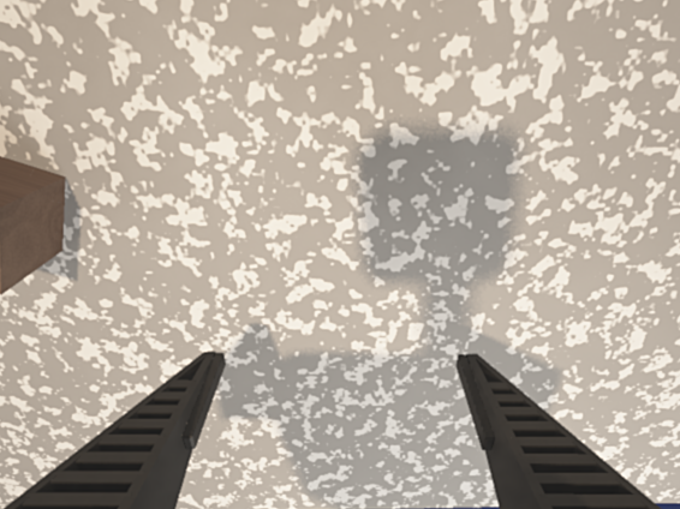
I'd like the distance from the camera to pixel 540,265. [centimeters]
~14.1 centimetres

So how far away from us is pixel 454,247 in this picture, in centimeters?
~13.8 centimetres

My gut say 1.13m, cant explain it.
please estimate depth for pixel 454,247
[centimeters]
~13.8 centimetres

